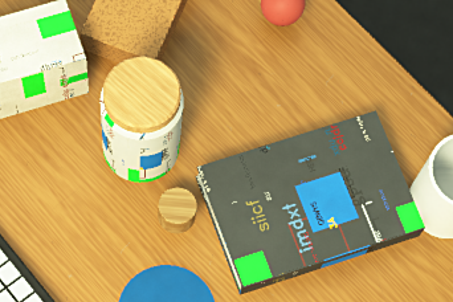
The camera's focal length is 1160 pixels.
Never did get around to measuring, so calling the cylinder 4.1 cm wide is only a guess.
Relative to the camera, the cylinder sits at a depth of 105.4 cm.
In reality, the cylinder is 3.4 cm wide.
